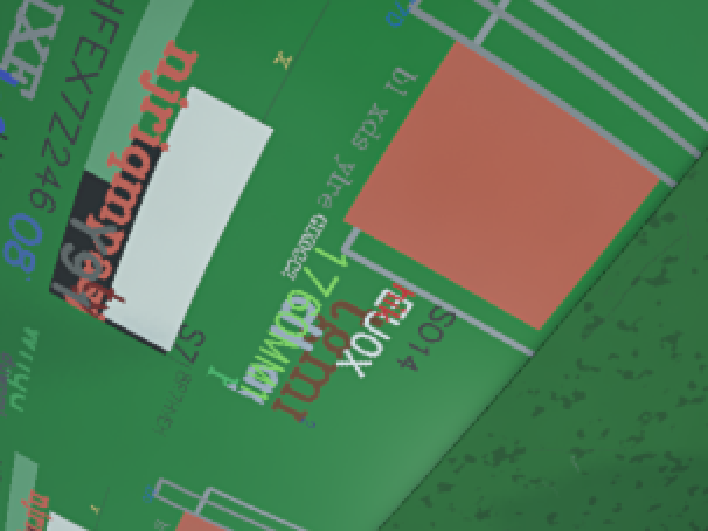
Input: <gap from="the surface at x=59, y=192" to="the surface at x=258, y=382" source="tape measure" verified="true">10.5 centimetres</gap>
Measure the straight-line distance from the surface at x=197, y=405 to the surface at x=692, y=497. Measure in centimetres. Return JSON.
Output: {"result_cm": 22}
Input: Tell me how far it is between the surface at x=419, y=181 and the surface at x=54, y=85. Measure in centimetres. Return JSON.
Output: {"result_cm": 13}
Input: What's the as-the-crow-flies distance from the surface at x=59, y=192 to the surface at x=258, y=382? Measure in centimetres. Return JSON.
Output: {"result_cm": 10.5}
